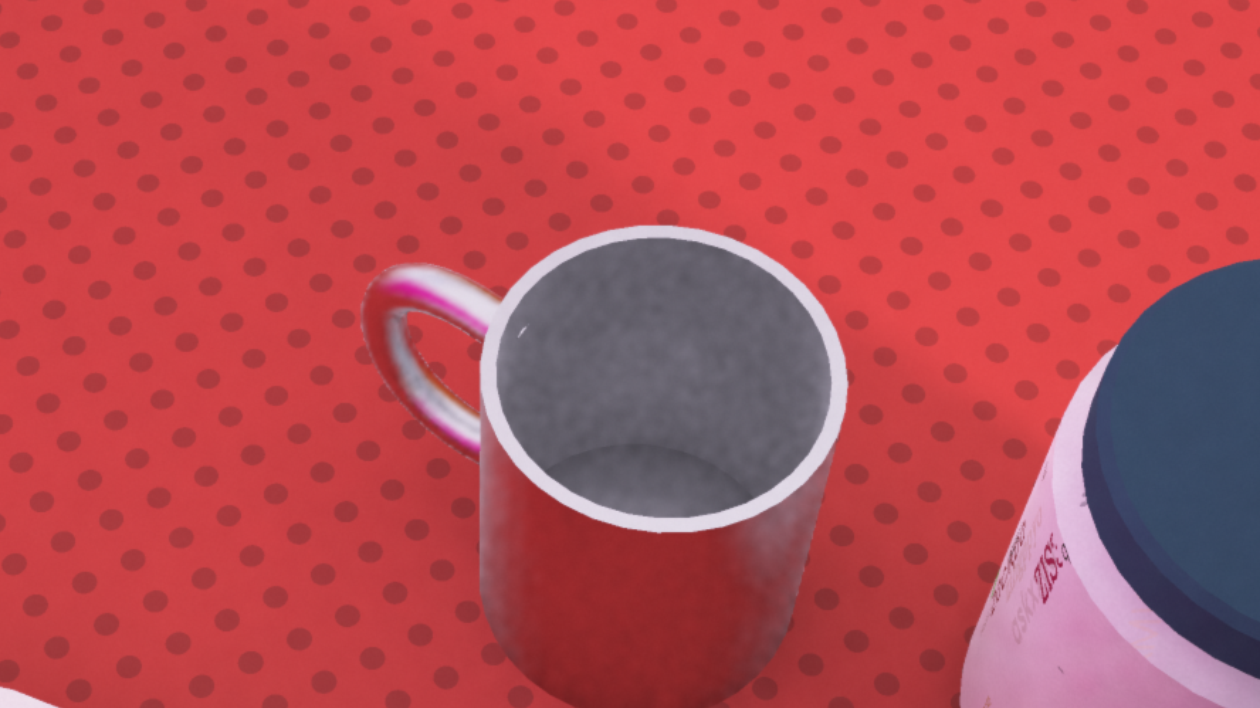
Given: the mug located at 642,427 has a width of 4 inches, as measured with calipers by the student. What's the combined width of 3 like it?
12 inches
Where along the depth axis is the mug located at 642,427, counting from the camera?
26.4 inches
